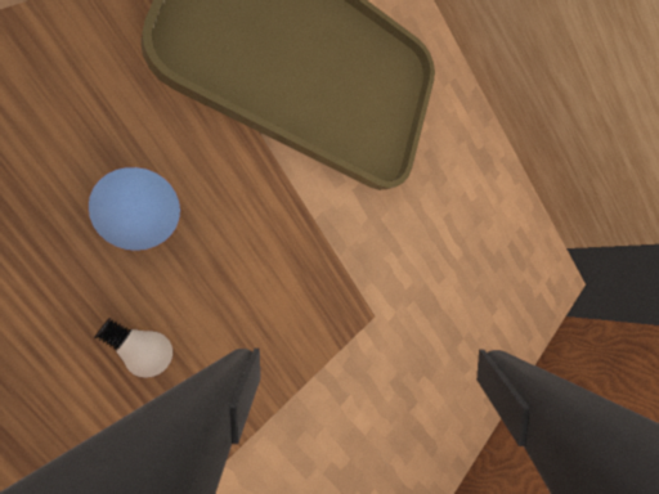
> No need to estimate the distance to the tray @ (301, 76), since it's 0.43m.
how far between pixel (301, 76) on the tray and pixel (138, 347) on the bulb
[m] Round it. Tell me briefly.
0.3m
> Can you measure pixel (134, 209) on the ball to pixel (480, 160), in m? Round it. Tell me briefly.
I get 0.45m.
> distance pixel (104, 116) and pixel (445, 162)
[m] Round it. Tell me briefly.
Straight line: 0.39m.
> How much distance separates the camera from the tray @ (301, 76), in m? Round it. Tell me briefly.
Using the given value, 0.43m.
